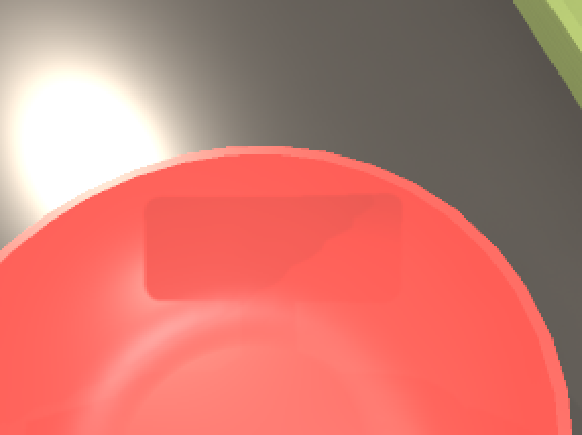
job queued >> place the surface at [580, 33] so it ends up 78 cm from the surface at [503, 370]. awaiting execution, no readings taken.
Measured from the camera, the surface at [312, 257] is 24.3 cm away.
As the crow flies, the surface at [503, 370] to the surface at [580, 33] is 12.7 cm.
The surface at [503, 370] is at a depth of 20.2 cm.
